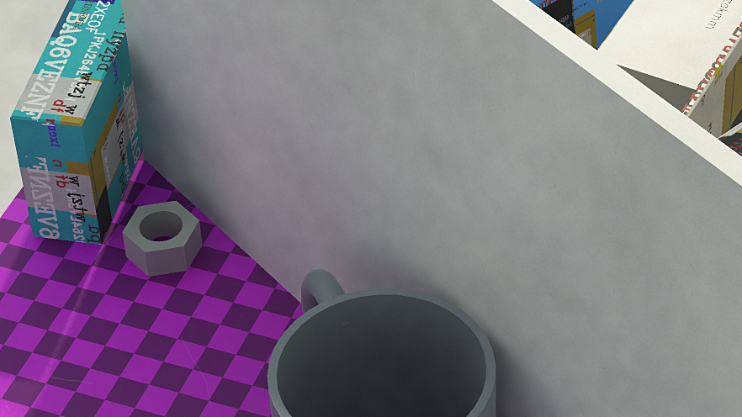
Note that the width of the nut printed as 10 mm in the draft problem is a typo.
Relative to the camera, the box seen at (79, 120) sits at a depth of 877 mm.
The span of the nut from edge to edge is 29 mm.
